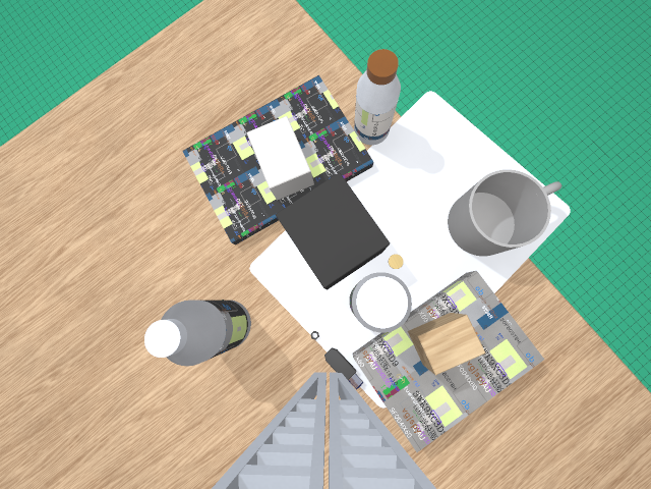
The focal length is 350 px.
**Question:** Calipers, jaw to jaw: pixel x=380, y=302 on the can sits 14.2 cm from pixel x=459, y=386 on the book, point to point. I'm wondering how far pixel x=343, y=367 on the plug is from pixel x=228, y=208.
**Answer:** ~20.9 cm

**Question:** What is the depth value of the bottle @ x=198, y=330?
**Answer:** ~27.1 cm

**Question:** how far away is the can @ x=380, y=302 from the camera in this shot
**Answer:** ~26.7 cm

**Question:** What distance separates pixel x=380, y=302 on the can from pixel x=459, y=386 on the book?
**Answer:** 14.2 cm

